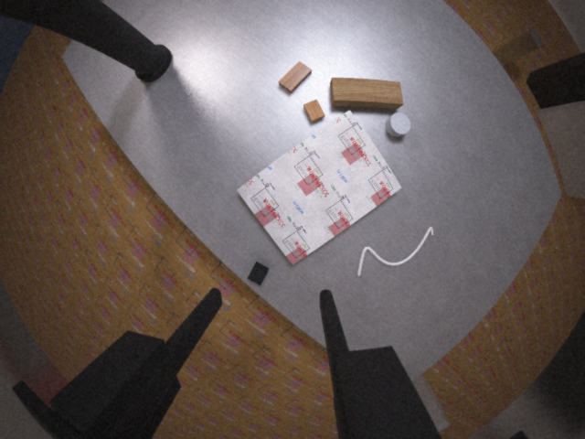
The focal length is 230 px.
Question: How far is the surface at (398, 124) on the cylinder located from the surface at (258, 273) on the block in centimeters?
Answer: 35.7 centimetres

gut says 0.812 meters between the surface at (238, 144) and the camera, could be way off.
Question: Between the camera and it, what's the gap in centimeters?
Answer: 38.1 centimetres

